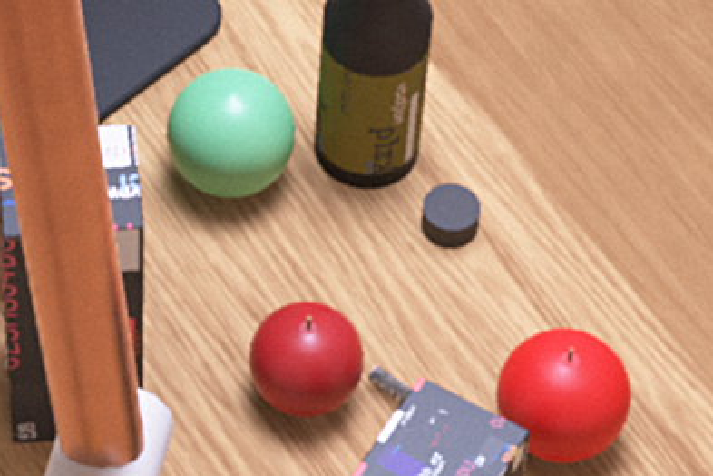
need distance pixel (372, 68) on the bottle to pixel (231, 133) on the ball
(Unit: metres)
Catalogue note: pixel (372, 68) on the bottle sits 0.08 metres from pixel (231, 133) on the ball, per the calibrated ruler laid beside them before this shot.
As the crow flies, pixel (372, 68) on the bottle to pixel (231, 133) on the ball is 0.08 metres.

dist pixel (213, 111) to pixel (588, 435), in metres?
In the real scene, pixel (213, 111) and pixel (588, 435) are separated by 0.25 metres, point to point.

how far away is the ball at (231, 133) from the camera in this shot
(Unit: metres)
The ball at (231, 133) sits 1.77 metres from the camera.

